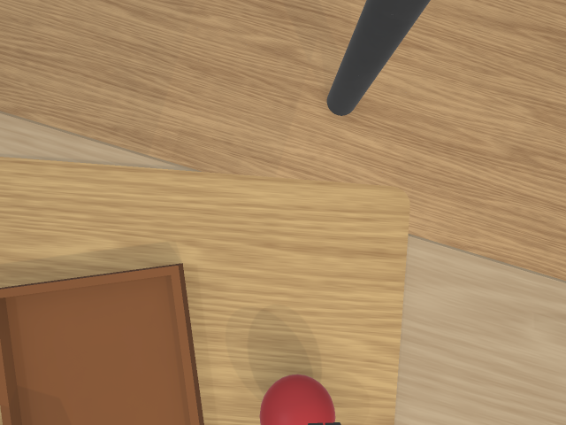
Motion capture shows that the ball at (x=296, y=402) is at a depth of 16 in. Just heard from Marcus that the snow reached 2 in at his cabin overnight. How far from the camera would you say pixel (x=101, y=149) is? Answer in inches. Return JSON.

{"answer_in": 18.8}

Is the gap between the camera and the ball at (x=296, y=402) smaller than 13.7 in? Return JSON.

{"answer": false}

